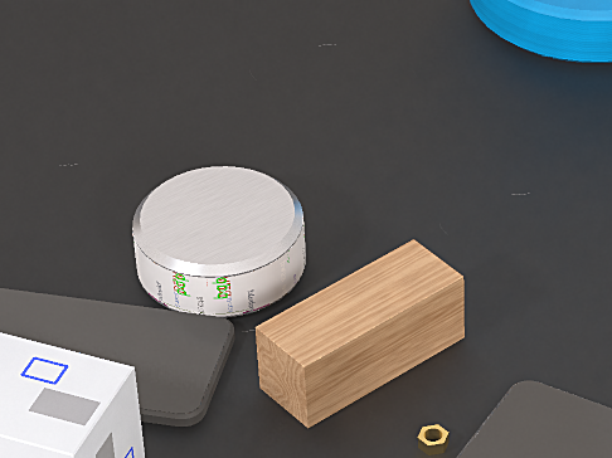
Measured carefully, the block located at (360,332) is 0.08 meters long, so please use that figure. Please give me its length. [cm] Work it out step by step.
True size = 8.0 cm (your figure)
So the length is 8.0 cm.
